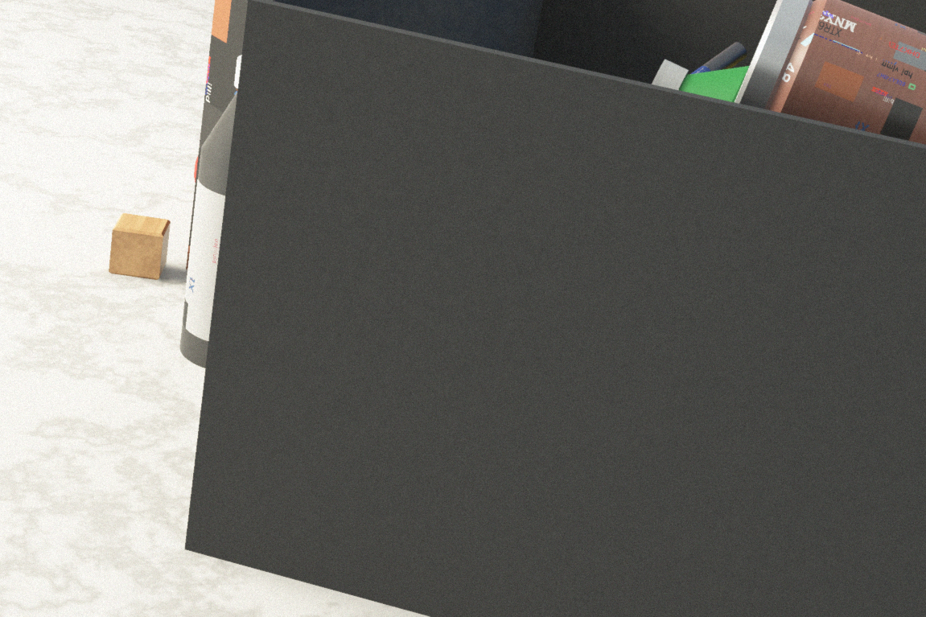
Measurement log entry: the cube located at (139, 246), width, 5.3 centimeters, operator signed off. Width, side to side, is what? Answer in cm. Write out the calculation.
True size = 5.3 cm (as stated)
There's nothing to calculate: the width is 5.3 cm.
